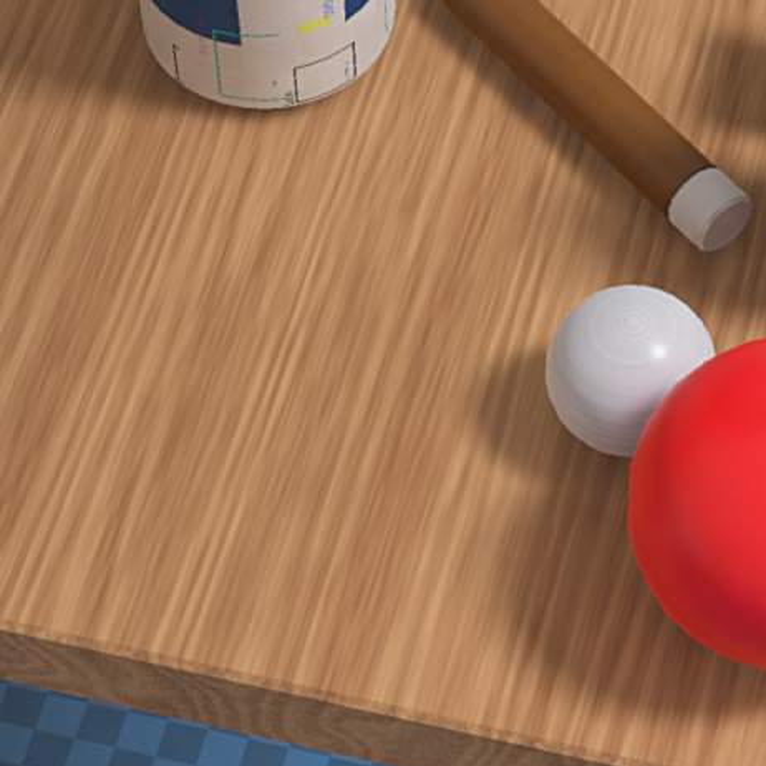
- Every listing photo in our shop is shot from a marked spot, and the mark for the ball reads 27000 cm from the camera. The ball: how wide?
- 4.1 cm.
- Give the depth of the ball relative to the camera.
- About 88.4 cm, going by the photo. Is 27000 cm a typo?
